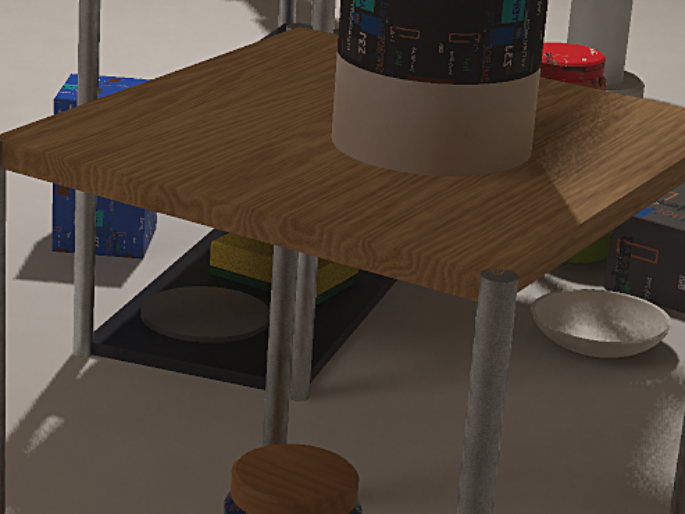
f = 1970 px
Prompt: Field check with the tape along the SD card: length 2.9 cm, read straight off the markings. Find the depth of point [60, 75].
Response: 195.1 cm.

